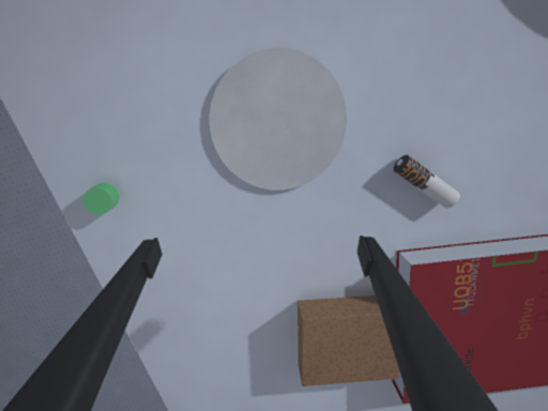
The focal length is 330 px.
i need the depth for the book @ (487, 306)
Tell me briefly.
About 24.8cm from the camera.
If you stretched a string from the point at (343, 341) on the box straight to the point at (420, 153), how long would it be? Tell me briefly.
Straight line: 15.1cm.
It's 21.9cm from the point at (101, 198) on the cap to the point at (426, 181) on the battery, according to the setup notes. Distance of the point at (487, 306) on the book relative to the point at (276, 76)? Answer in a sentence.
It comes to 23cm.
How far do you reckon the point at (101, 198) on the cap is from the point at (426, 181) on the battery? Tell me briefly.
From what you told me, 21.9cm.
